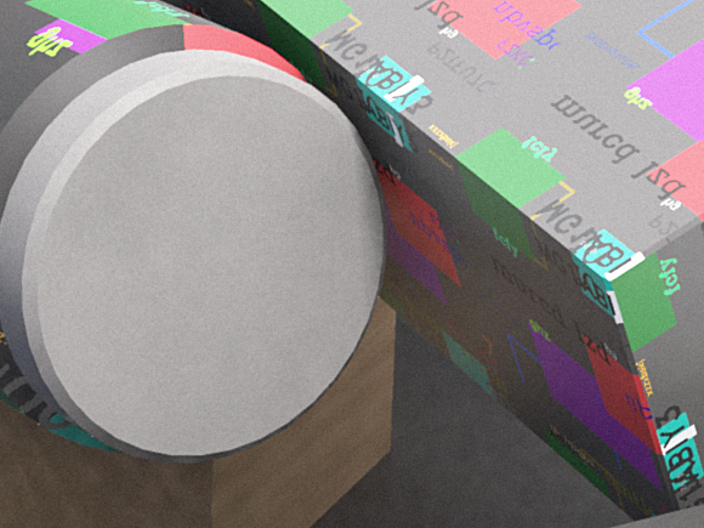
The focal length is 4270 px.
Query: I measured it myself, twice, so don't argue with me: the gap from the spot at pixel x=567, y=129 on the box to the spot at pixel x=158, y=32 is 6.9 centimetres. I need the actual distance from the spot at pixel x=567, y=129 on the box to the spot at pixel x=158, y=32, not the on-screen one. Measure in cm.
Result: 6.9
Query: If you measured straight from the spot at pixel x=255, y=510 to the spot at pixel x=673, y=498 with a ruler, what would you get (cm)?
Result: 10.9
